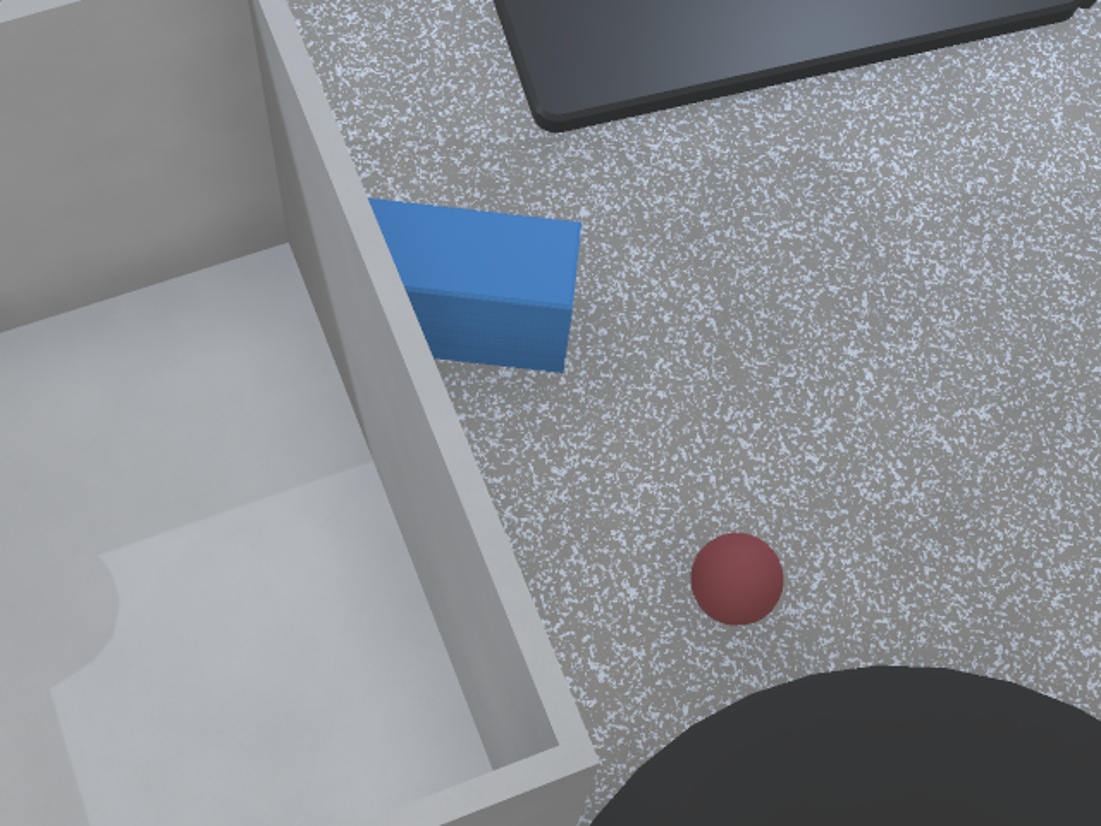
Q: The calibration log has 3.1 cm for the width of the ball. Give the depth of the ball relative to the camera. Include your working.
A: Physical span = 3.1 cm (your figure)
Edge pixels: (690, 579), (783, 579)
Span in the image = 783 - 690 = 93 px
Focal length ≈ 1740 px
Distance = focal length * physical span / span in the image = 1740 * 3.1 / 93 = 58.0 cm
